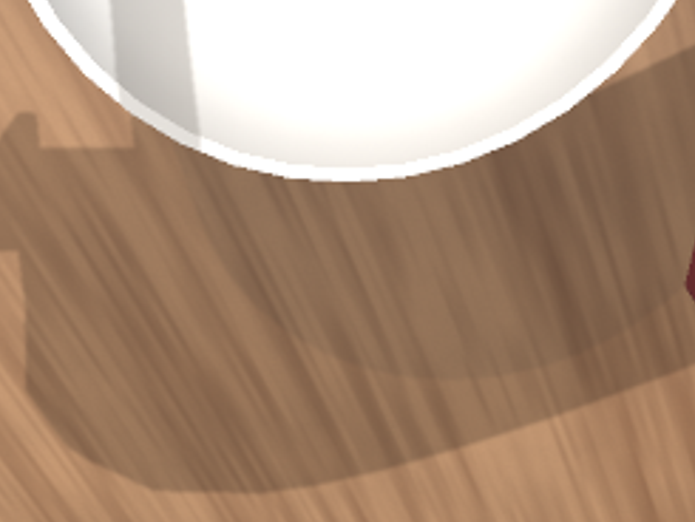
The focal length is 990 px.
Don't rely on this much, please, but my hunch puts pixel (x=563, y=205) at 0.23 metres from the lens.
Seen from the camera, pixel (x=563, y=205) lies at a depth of 0.256 metres.
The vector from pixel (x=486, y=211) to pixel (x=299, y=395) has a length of 0.075 metres.
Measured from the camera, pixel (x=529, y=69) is 0.208 metres away.
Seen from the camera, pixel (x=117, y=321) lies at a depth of 0.262 metres.
